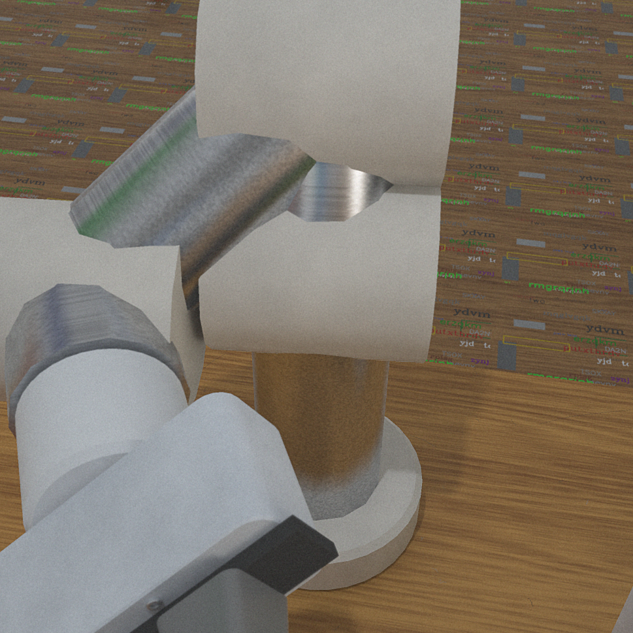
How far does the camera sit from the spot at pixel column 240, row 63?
360 millimetres
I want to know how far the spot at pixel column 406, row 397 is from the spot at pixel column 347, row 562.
156 millimetres
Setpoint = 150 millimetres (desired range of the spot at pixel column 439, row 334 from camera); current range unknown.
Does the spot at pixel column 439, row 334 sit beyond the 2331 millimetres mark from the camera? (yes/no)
no
